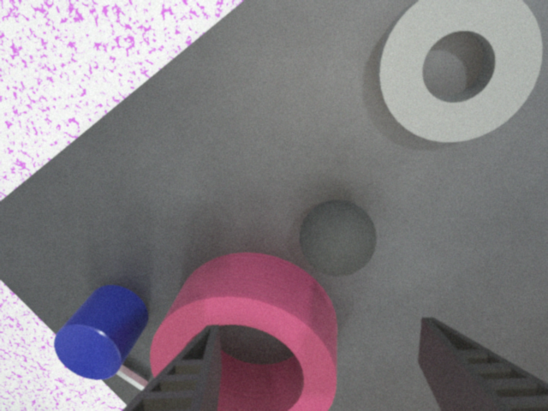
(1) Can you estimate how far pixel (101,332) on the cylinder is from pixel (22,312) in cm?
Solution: 11.1 centimetres
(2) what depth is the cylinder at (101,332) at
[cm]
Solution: 26.4 centimetres
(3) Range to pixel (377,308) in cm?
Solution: 28 centimetres
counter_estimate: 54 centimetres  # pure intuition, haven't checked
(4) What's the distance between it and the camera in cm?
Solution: 28 centimetres
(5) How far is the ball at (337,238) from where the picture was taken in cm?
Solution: 21.8 centimetres
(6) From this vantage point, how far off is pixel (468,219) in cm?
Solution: 24.7 centimetres
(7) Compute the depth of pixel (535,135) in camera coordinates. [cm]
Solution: 22.3 centimetres
